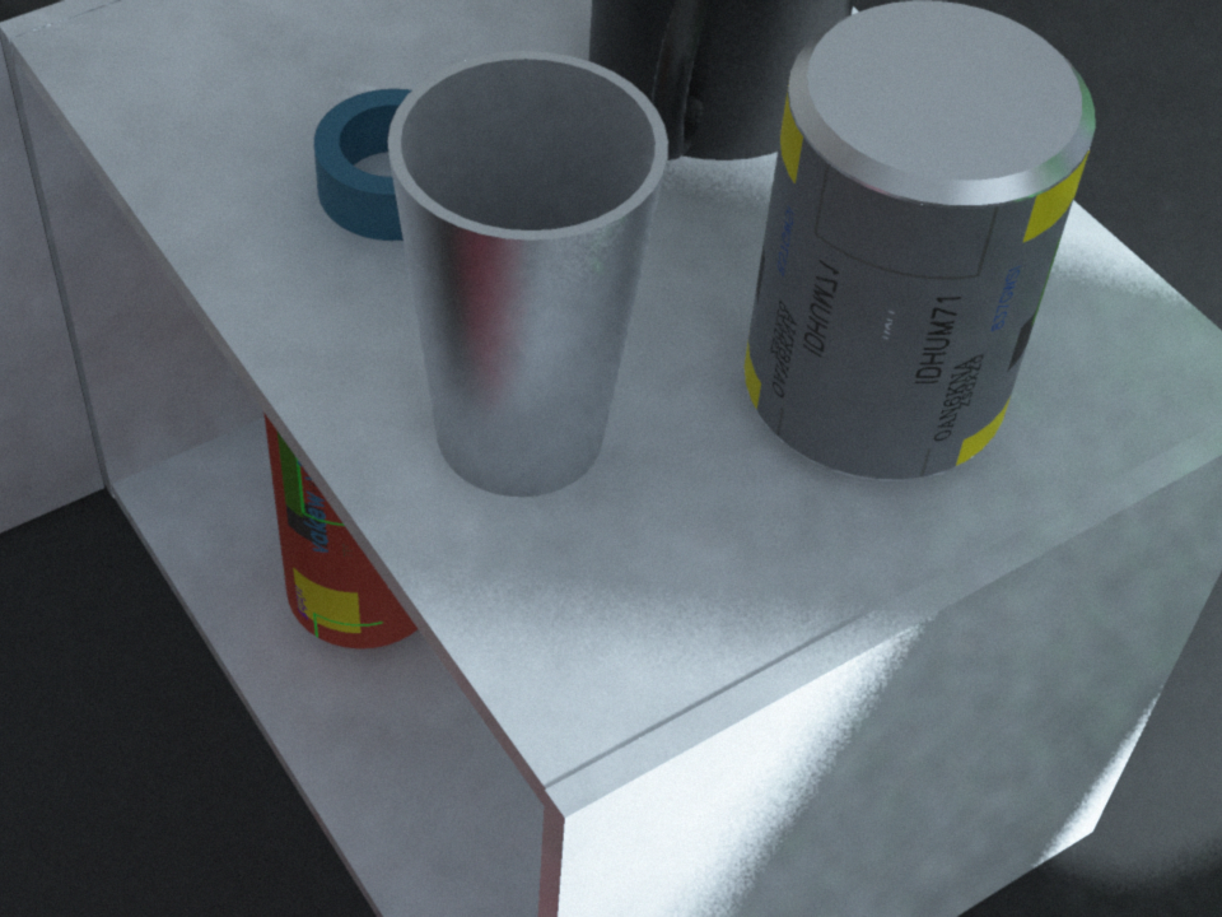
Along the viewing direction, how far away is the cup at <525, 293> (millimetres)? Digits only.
462
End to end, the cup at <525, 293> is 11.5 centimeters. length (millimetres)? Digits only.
115
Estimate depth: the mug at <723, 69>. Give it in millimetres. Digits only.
591
